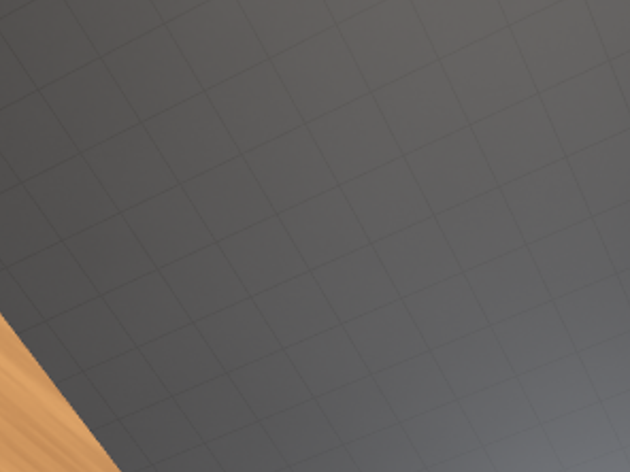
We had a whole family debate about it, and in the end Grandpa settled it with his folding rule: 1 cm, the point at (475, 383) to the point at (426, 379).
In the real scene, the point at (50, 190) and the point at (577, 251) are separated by 10 cm, point to point.
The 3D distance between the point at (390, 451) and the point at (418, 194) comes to 6 cm.
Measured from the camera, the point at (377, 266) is 20 cm away.
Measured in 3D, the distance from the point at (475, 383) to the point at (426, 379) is 1 cm.
